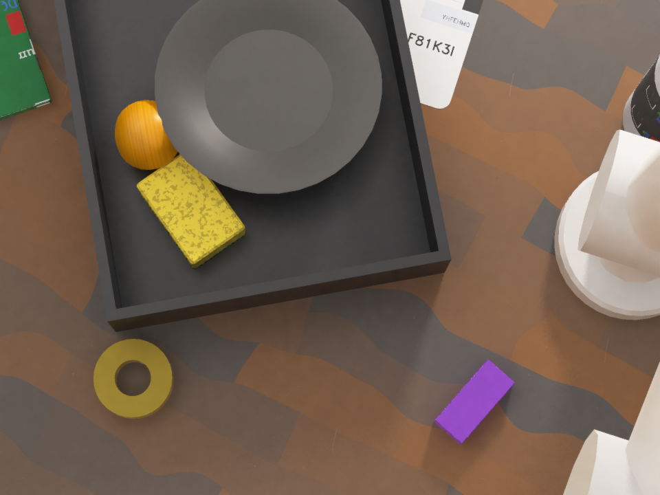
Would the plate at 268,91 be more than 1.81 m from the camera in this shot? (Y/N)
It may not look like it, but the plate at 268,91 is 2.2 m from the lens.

Y

